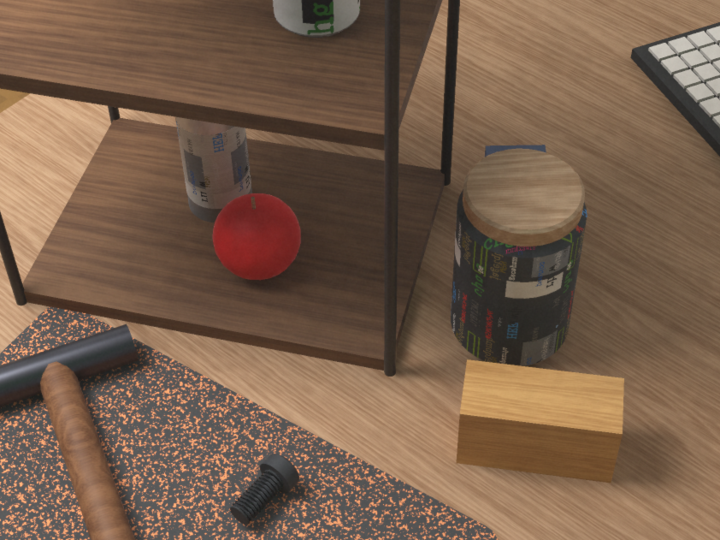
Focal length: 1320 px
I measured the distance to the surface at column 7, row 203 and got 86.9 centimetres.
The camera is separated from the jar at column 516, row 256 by 69.8 centimetres.
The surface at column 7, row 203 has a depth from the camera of 86.9 centimetres.
